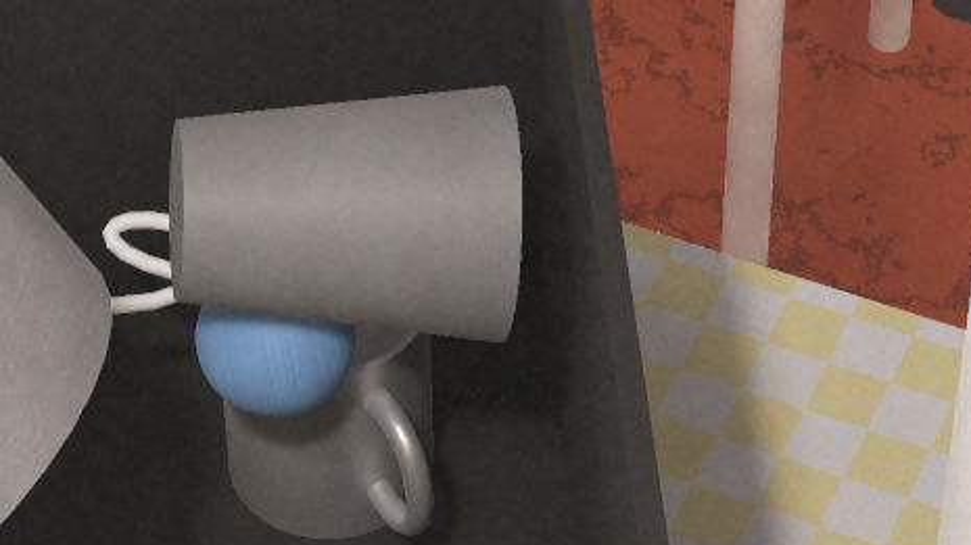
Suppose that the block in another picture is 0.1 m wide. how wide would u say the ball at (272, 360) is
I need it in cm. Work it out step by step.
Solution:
Depth ≈ 152.3 cm
Endpoints: (199, 356), (346, 374)
Size in the image = √((346 - 199)² + (374 - 356)²) = 148 px
Focal length ≈ 4320 px
Actual size = depth × size in the image / focal length = 152.3 × 148 / 4320 = 5.2 cm
